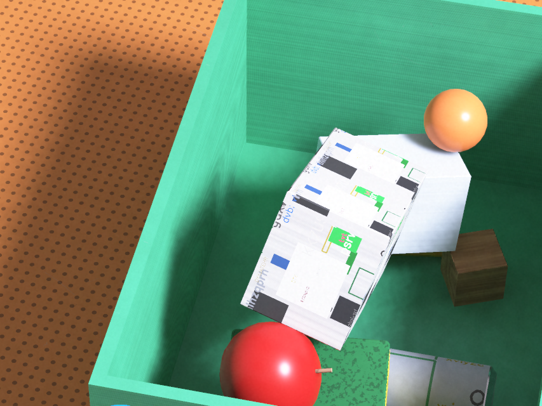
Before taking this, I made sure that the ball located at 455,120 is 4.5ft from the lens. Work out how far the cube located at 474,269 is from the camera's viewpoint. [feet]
4.6

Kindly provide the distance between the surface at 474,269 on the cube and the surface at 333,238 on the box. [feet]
0.7

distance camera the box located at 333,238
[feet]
4

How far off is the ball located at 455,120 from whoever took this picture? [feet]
4.5

